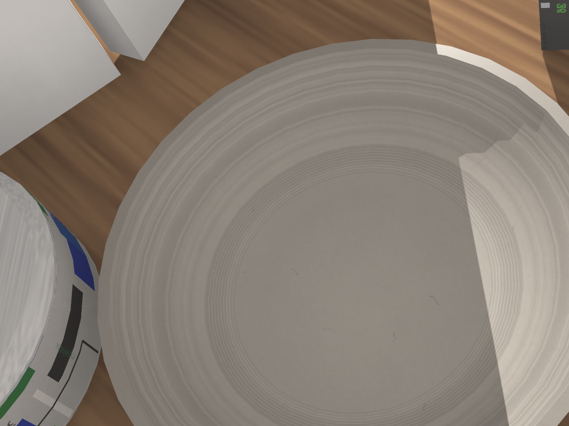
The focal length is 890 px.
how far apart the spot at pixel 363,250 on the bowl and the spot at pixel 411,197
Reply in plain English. 1.9 centimetres
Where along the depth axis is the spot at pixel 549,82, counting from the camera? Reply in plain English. Depth: 23.5 centimetres.
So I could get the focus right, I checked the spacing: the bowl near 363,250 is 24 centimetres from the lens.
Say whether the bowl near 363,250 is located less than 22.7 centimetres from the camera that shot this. nope
